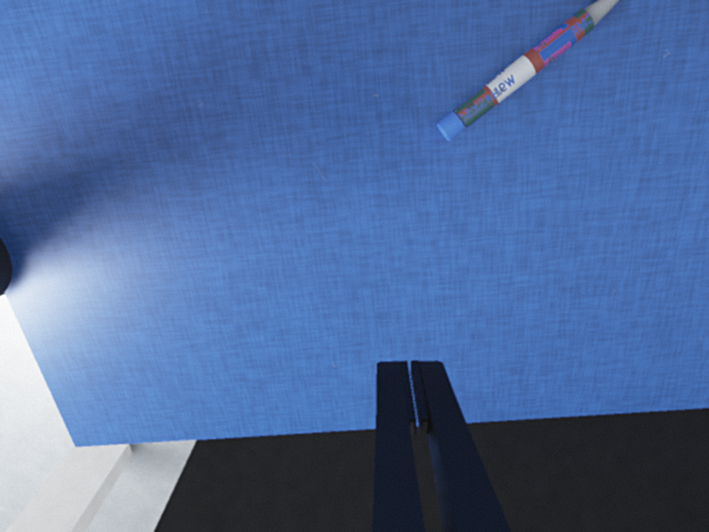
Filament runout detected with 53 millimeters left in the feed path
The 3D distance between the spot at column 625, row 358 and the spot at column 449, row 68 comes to 282 millimeters.
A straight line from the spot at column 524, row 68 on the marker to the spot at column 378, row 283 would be 180 millimeters long.
